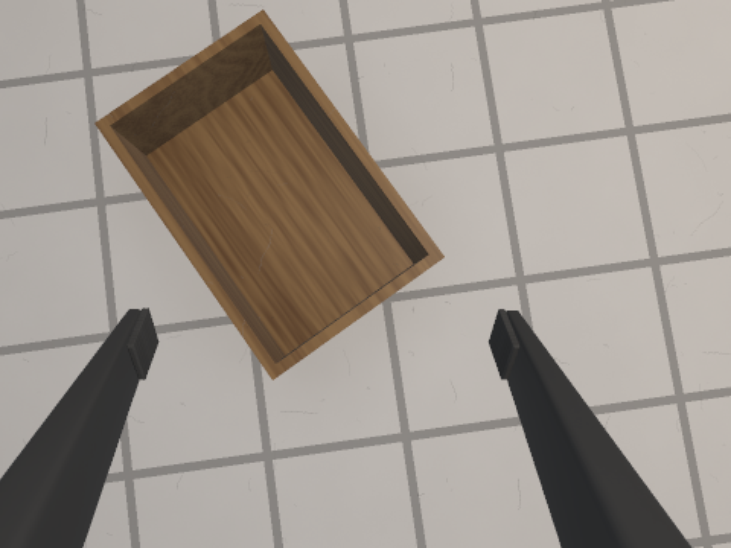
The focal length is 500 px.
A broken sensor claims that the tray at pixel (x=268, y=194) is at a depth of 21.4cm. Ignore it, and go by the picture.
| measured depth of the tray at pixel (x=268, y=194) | 20.9cm. |
